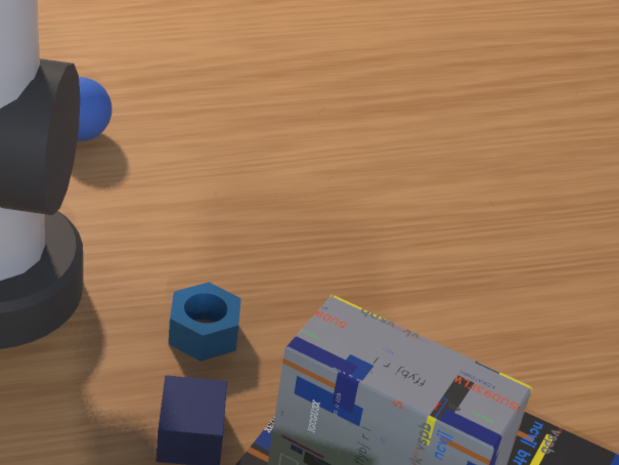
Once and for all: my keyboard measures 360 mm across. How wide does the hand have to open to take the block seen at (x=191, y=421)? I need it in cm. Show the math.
Distance ≈ 62.0 cm
Endpoints: (160, 418), (223, 424)
Span in the image = √((223 - 160)² + (424 - 418)²) = 63 px
Focal length ≈ 1230 px
Real span = distance · span in the image / focal length = 62.0 · 63 / 1230 = 3.2 cm
